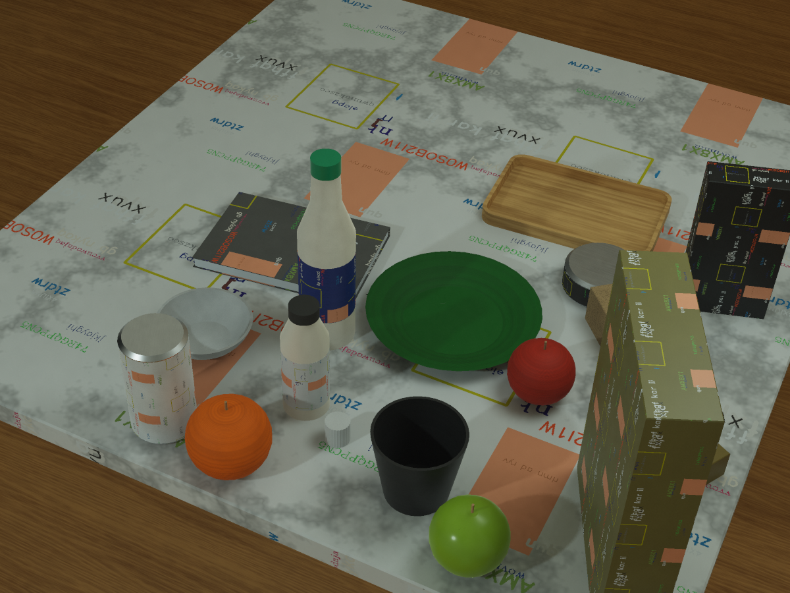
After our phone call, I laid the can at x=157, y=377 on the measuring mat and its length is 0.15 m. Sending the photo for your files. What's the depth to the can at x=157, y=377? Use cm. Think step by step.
Physical size = 15.0 cm, as given
Edge pixels: (148, 313), (170, 443)
Apparent size = sqrt((170 - 148)**2 + (443 - 313)**2) = 132 px
Focal length ~ 1240 px
Depth = focal length * physical size / apparent size = 1240 * 15.0 / 132 = 140.9 cm
